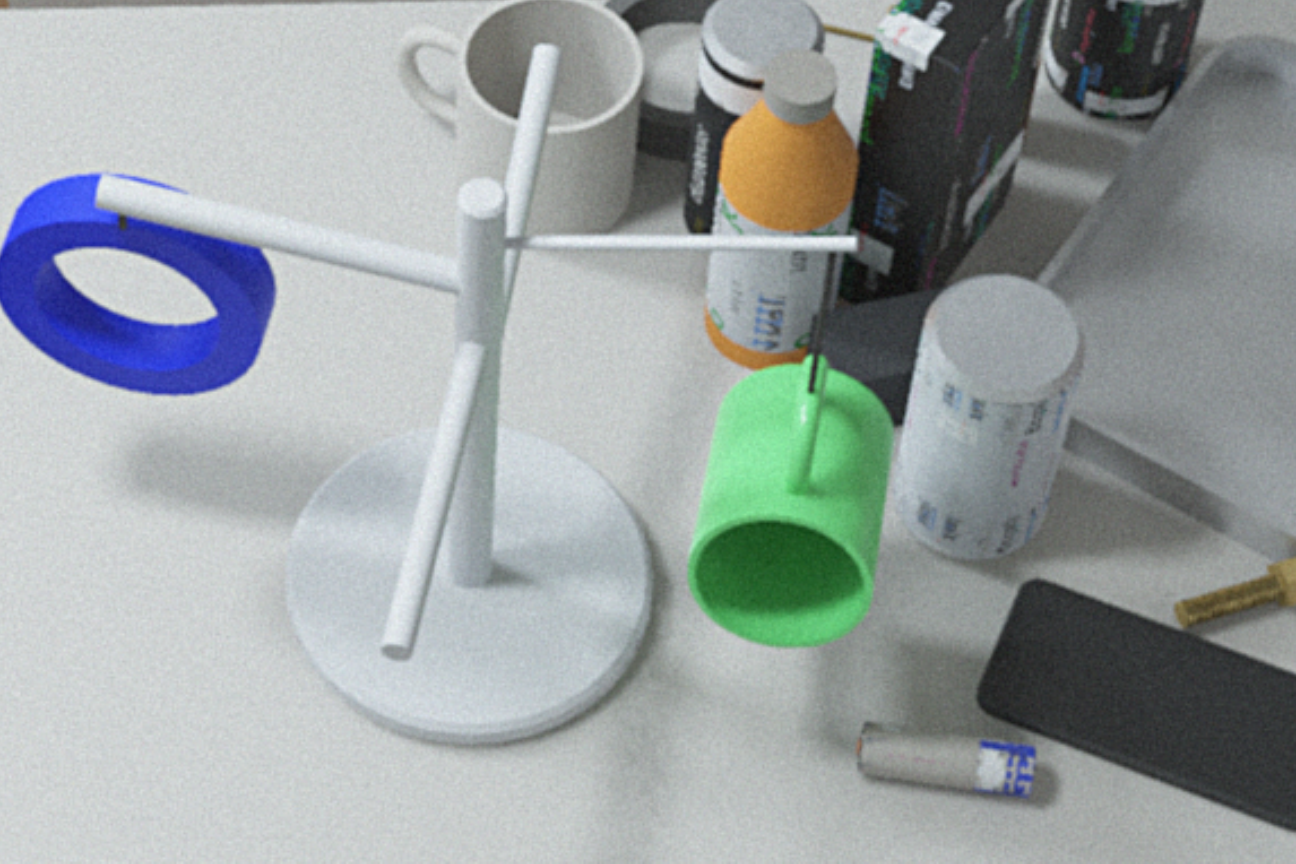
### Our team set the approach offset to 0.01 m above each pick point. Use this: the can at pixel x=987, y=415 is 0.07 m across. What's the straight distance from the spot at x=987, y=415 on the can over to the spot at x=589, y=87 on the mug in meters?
approximately 0.32 m

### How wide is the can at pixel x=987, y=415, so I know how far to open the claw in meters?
0.07 m

